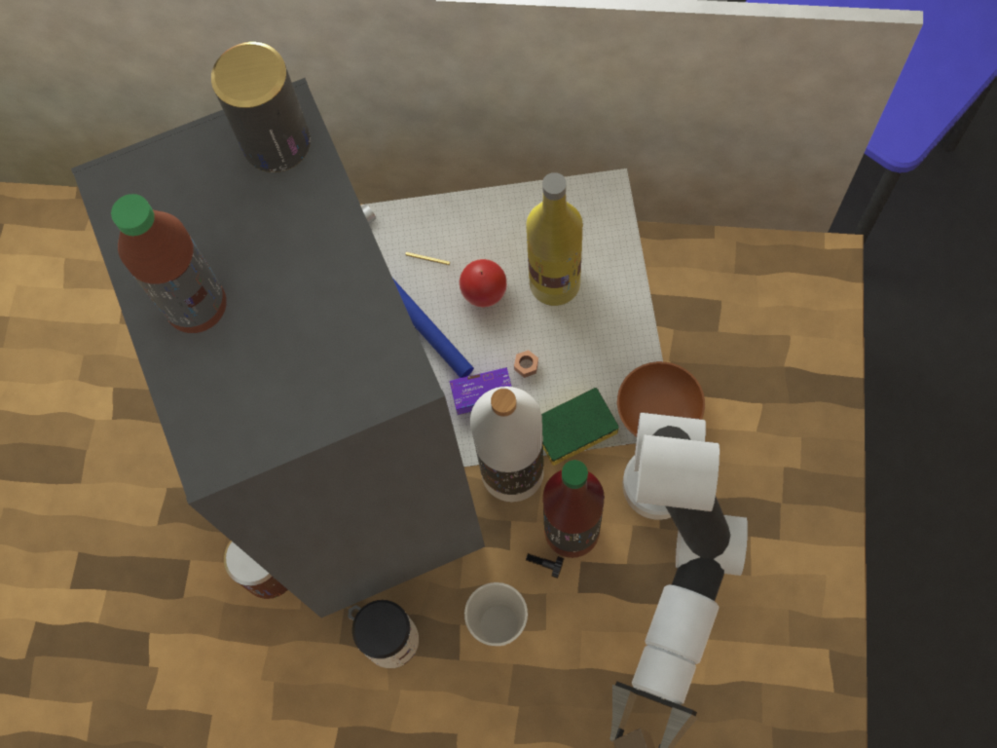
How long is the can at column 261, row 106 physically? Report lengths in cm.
Approximately 12.9cm.

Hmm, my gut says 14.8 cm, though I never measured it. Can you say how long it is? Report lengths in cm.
Approximately 12.9cm.

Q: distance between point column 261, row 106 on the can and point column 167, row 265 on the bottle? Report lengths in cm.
Approximately 17cm.

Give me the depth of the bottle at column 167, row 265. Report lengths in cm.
Approximately 100.2cm.

